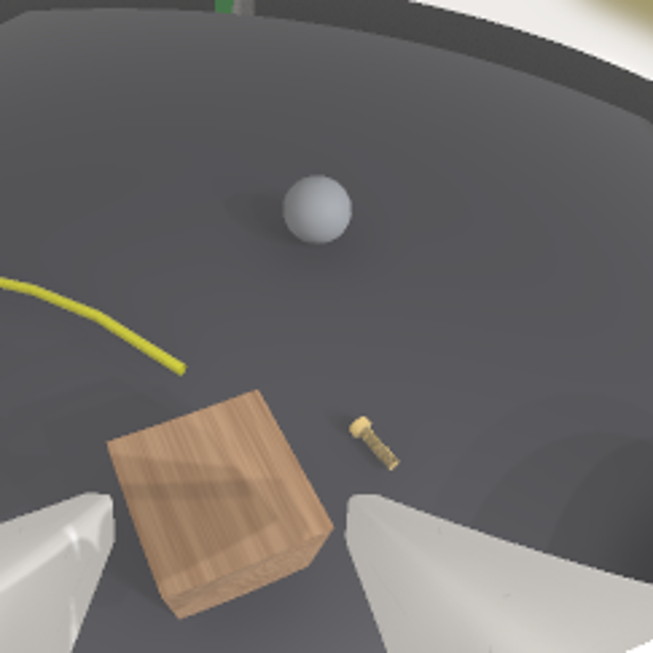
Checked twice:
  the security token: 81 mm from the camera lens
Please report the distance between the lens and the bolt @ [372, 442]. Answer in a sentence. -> The distance between the lens and the bolt @ [372, 442] is 212 mm.
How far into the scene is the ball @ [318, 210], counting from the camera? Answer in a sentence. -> The range from the camera to the ball @ [318, 210] is 268 mm.
